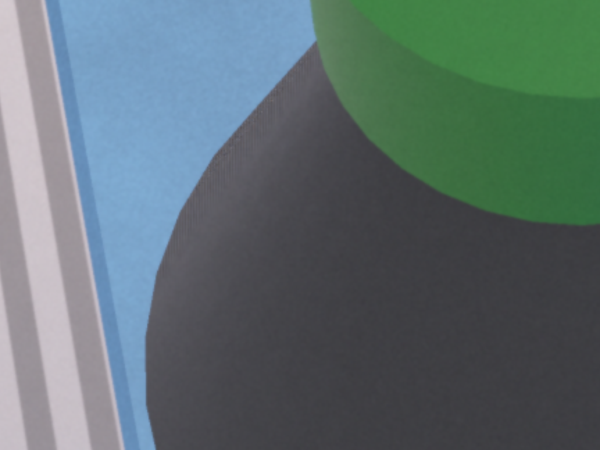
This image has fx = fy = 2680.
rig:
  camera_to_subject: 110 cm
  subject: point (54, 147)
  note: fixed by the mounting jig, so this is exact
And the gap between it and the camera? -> 110 cm.
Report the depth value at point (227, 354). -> 16.6 cm.
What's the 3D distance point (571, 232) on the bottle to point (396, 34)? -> 1.9 cm.
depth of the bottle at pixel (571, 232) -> 14.1 cm.
